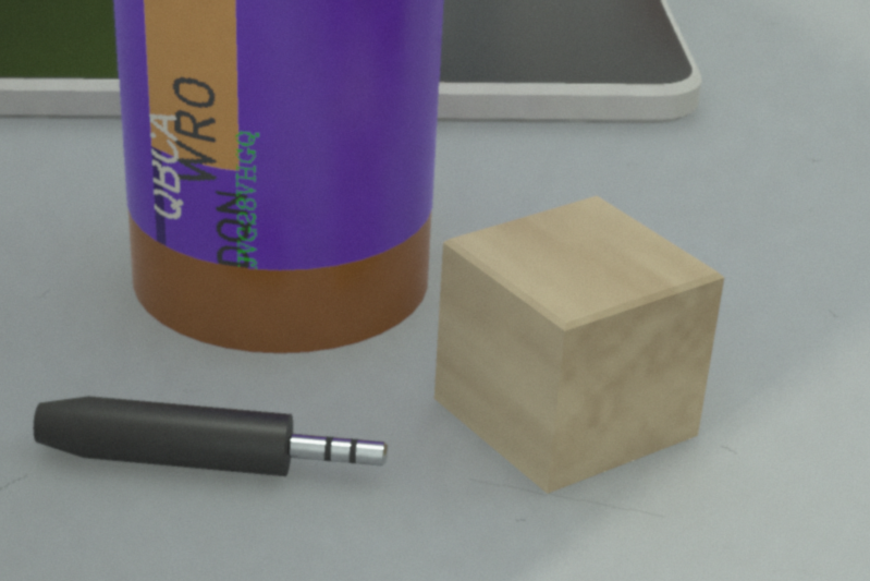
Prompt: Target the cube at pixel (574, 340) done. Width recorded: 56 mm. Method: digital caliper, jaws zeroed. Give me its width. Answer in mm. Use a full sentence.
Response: The cube at pixel (574, 340) measures 56 mm across.

